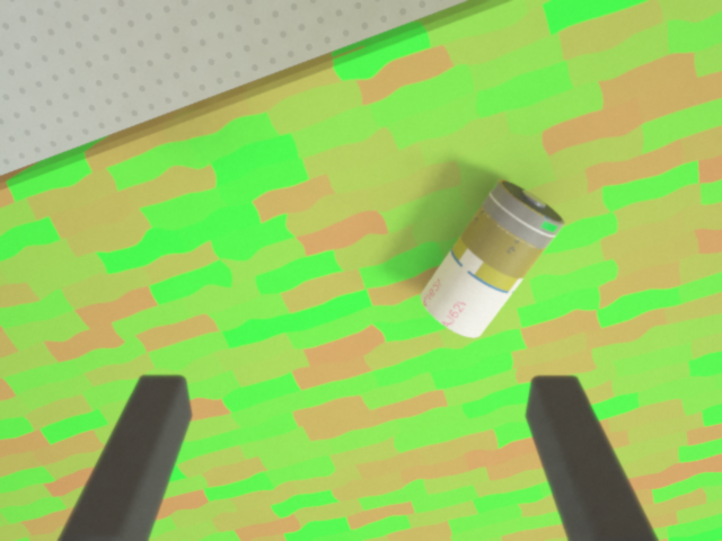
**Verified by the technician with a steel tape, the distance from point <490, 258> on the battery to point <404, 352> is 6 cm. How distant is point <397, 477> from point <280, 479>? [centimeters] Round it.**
5 cm

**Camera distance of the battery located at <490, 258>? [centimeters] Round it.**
19 cm

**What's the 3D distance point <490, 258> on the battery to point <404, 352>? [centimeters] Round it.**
6 cm

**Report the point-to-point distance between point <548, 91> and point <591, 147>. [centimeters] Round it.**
2 cm

